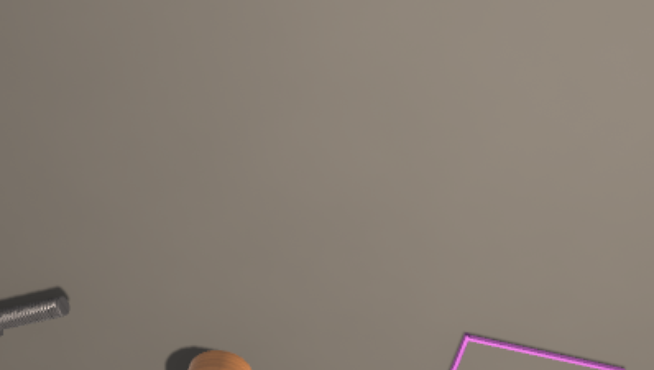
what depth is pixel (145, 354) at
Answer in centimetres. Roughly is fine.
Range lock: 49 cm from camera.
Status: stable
49 cm
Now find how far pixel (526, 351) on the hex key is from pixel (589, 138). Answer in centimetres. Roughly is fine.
approx. 12 cm
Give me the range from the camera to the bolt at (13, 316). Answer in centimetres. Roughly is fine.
approx. 47 cm
